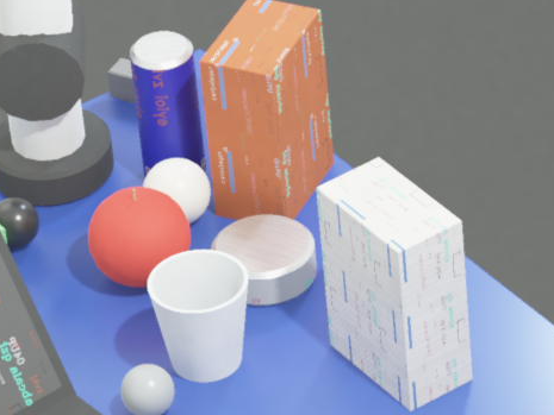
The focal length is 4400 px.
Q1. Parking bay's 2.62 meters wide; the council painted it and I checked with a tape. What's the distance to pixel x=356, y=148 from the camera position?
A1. 5.24 meters

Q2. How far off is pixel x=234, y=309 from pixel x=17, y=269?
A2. 0.18 meters

